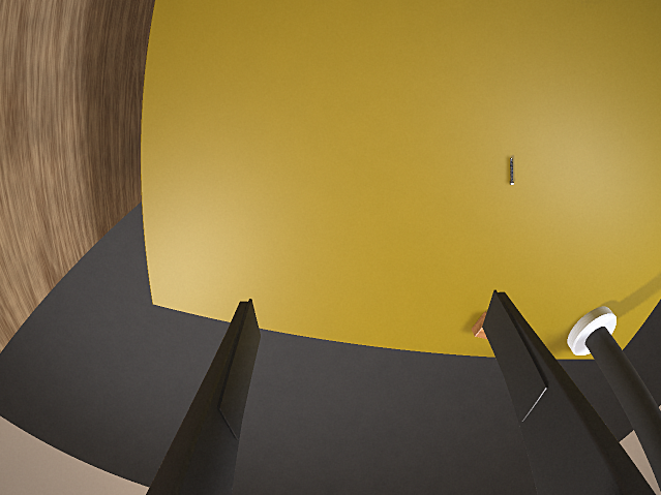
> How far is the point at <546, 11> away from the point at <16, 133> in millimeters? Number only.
535
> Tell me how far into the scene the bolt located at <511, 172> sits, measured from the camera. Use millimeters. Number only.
270
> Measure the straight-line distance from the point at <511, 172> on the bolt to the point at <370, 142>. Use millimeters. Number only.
137
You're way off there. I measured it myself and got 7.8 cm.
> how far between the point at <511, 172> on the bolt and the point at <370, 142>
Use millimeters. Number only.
78
